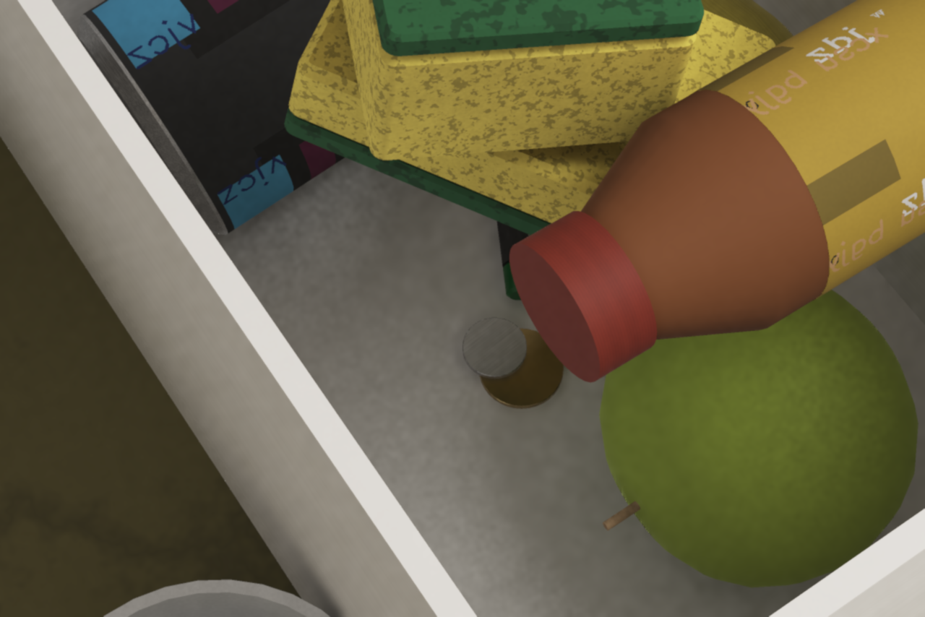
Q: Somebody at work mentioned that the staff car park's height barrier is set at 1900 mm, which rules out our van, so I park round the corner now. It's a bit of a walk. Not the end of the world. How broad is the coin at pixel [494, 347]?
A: 18 mm
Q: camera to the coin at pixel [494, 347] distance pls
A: 524 mm
